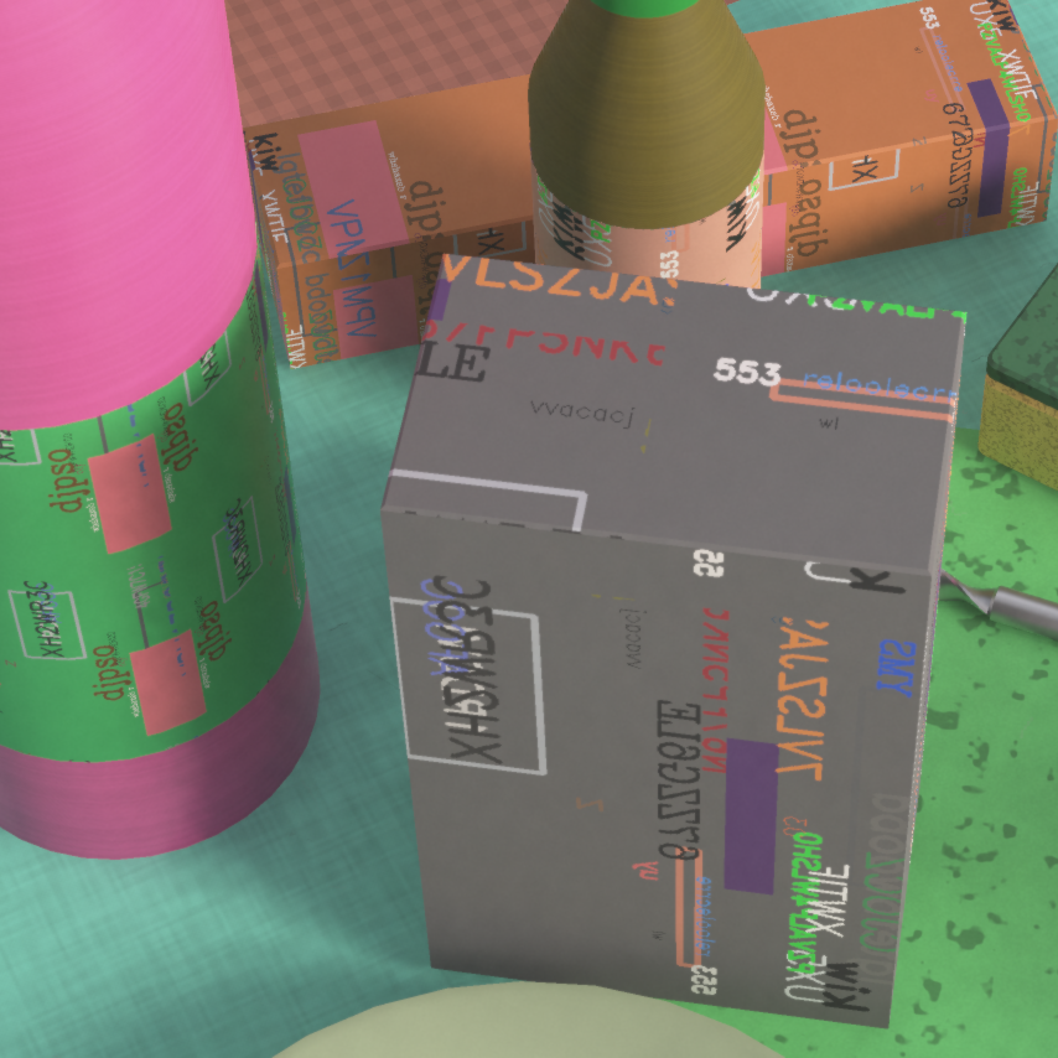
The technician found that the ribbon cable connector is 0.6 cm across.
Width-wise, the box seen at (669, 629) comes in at 10.1 cm.
